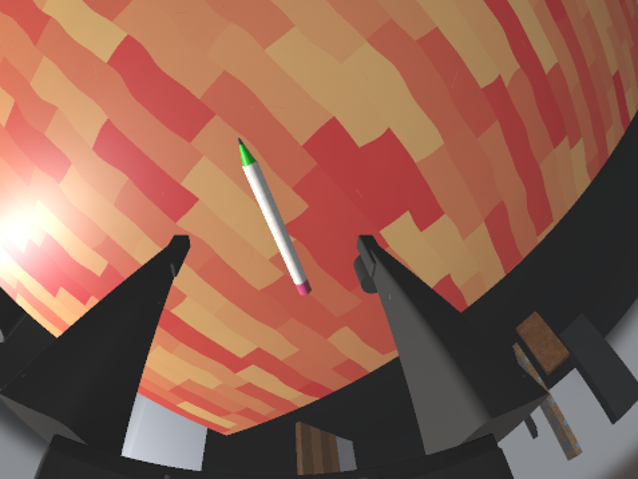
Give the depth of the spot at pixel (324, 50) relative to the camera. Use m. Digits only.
0.15
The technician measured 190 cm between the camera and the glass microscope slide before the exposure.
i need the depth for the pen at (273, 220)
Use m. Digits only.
0.188
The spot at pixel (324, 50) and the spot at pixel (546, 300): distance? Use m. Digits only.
2.282
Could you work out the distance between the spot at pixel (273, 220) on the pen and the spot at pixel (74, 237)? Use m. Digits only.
0.173
